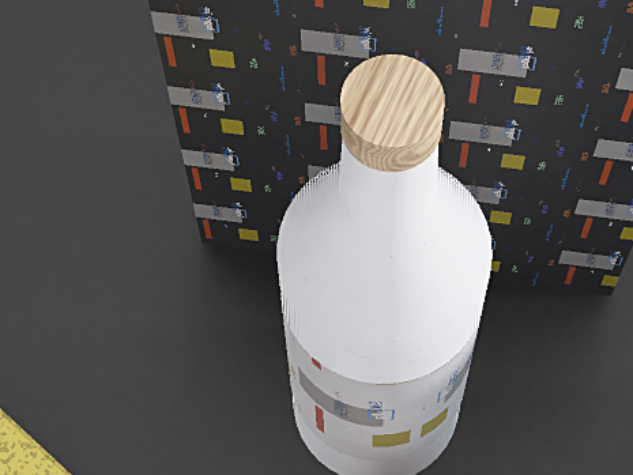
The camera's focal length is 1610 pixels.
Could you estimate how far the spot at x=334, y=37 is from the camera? 569 millimeters
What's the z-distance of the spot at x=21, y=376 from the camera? 749 millimeters
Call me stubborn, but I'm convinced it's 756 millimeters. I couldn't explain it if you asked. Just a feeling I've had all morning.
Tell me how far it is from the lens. 749 millimeters
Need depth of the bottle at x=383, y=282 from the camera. 530 millimeters
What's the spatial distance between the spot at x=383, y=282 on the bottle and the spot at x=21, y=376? 274 millimeters
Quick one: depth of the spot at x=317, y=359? 590 millimeters
